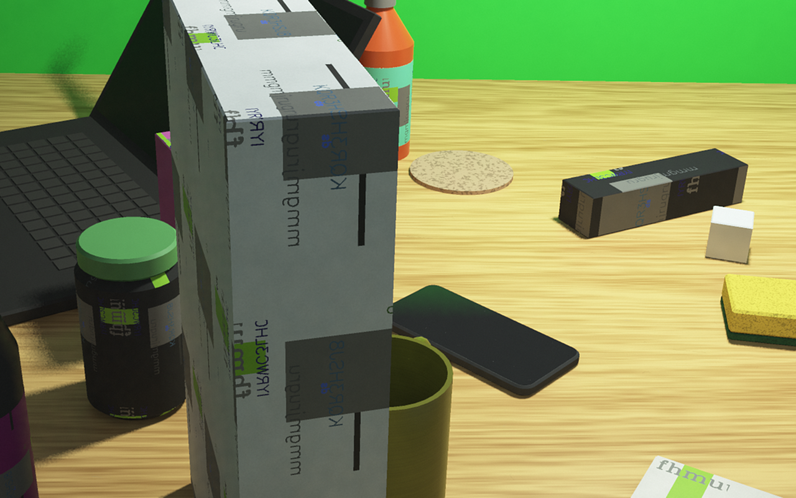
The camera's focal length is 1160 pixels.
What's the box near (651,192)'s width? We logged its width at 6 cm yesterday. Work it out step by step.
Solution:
True size = 6.0 cm (as stated)
Answer: 6.0 cm
